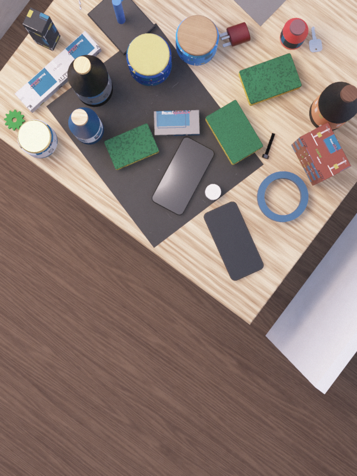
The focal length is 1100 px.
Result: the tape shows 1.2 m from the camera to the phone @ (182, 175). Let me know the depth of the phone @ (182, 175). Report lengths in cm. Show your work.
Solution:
Distance ≈ 120.0 cm, as given
So the depth is 120.0 cm.
